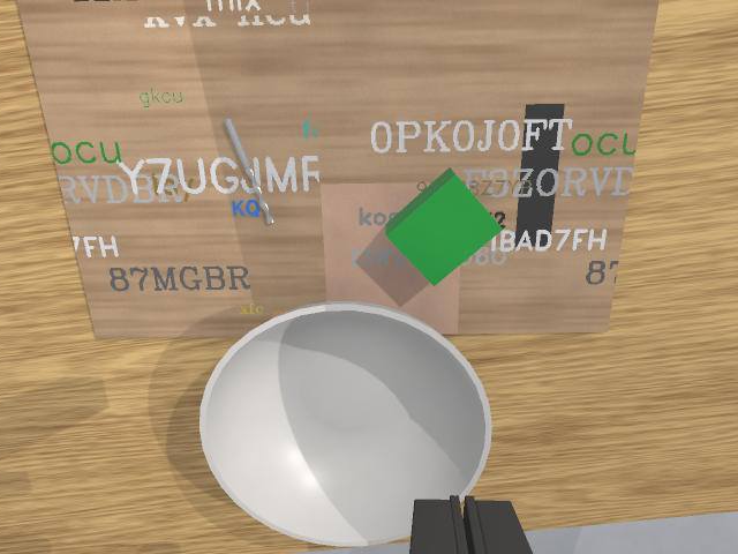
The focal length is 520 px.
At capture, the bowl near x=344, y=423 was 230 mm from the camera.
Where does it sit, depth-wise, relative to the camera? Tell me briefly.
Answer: 230 mm.
